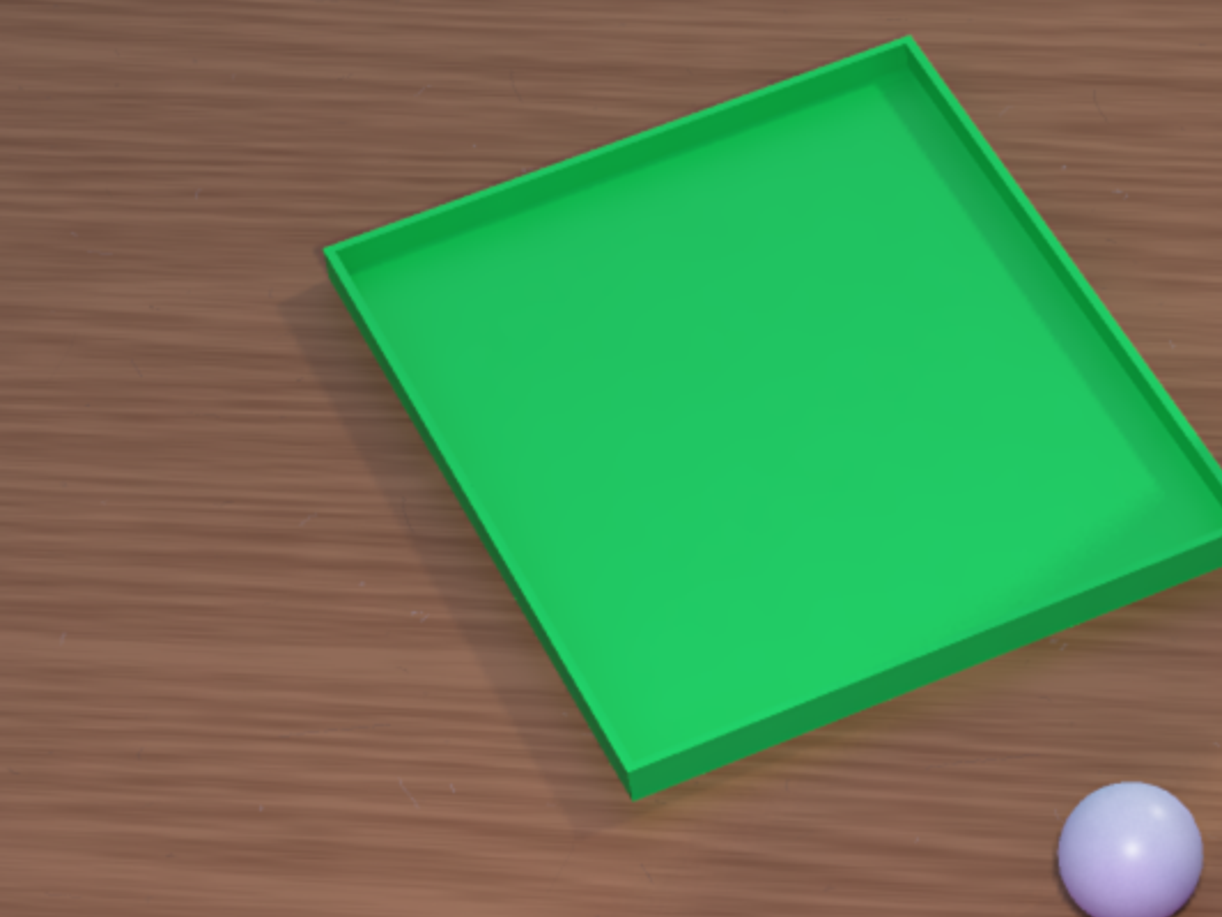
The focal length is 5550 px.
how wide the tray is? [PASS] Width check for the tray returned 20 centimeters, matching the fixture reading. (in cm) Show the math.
Actual size = 20.0 cm (your figure)
Answer: 20.0 cm
